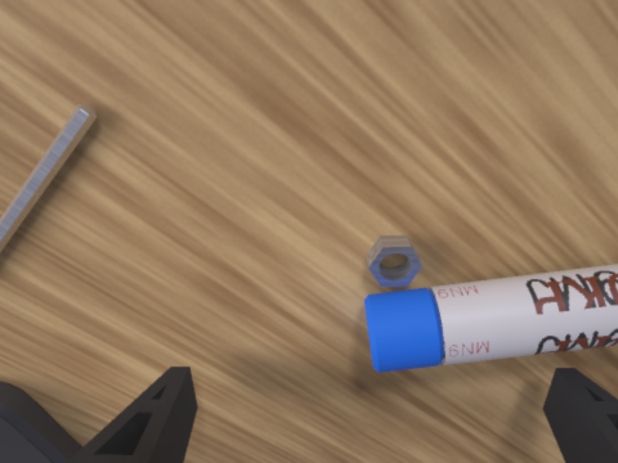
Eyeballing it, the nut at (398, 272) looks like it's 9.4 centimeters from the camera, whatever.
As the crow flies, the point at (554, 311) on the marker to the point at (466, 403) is 4.5 centimeters.
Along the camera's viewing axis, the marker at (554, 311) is 8.6 centimeters out.
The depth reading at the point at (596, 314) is 8.5 centimeters.
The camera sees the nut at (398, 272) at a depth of 9.6 centimeters.
